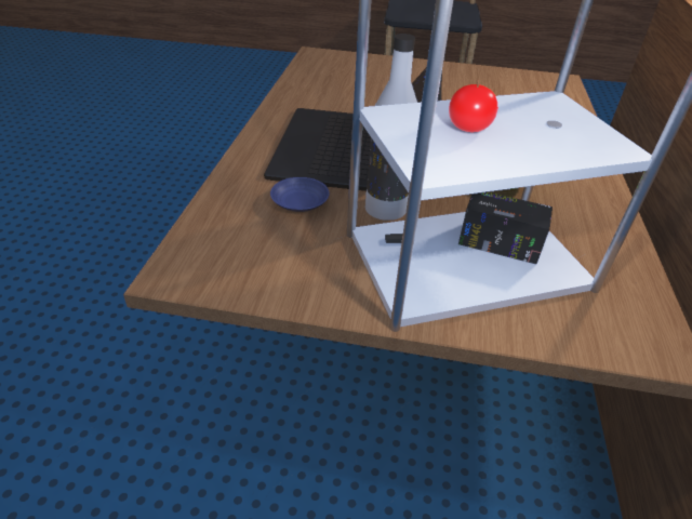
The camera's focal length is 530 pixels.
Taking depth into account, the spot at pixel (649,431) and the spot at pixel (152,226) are 63 in apart.
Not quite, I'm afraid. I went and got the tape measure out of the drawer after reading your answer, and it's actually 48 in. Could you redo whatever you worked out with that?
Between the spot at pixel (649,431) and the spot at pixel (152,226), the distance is 48 in.
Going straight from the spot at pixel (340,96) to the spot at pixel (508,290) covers 22 in.
